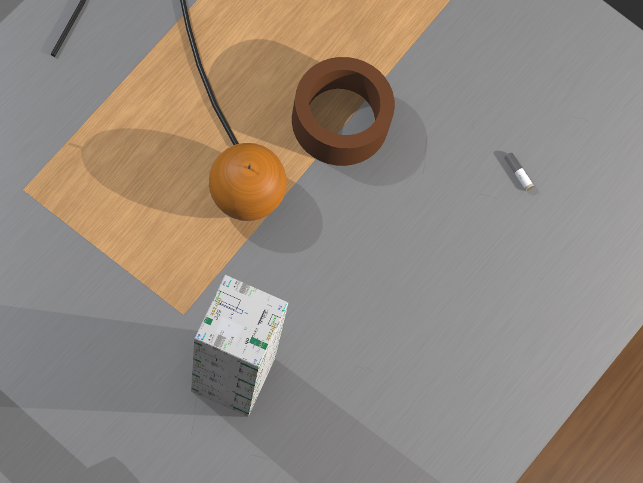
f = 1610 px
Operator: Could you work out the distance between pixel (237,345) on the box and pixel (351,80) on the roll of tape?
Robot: 0.41 metres.
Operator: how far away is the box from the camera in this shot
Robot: 1.46 metres.
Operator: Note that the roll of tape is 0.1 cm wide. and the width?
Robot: It looks closer to 0.1 metres, so I'd double-check that 0.1 cm.
